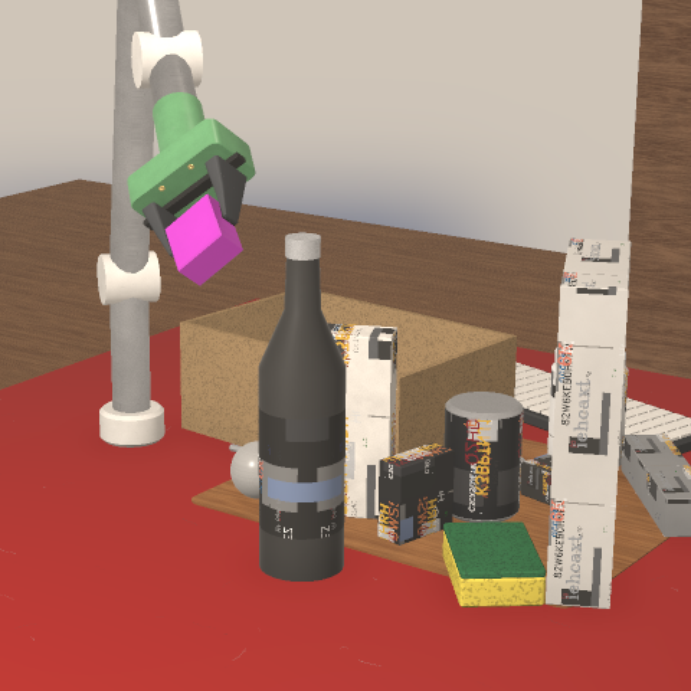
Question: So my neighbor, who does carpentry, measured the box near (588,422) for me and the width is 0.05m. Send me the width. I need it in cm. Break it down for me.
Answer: True size = 5.0 cm (as stated)
There's nothing to calculate: the width is 5.0 cm.
